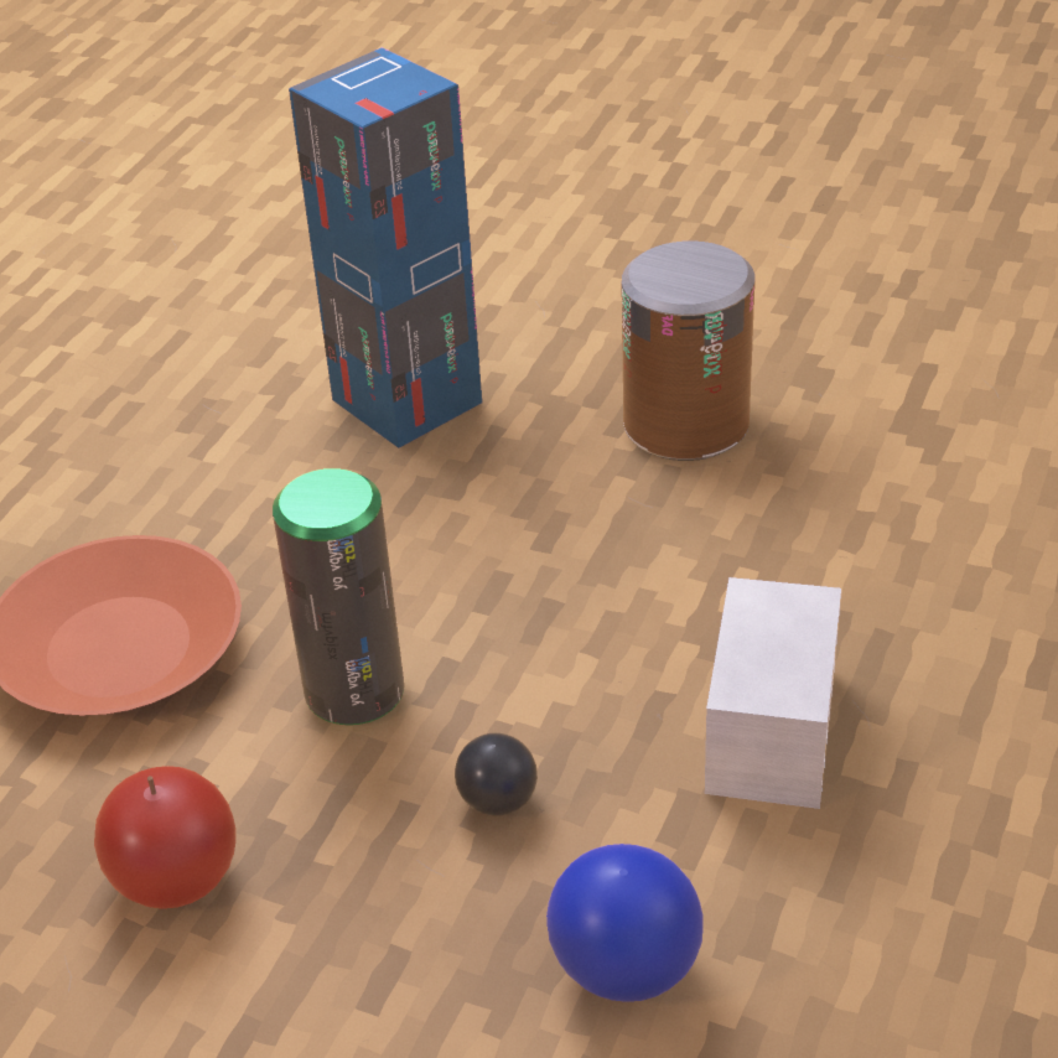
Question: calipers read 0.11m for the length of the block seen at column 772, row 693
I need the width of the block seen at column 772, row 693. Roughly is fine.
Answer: 0.06m.

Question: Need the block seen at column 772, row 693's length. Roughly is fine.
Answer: 0.11m.

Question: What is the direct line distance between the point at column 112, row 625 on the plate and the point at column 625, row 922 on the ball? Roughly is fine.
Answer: 0.38m.

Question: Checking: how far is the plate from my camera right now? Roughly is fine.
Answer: 1.05m.

